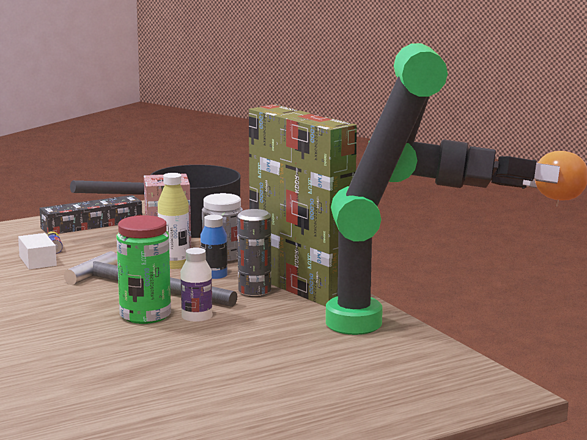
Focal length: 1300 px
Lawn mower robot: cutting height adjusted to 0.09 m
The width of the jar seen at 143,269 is 0.08 m.
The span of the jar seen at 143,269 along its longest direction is 0.16 m.
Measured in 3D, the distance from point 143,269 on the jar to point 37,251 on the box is 0.34 m.
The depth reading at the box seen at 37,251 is 2.2 m.
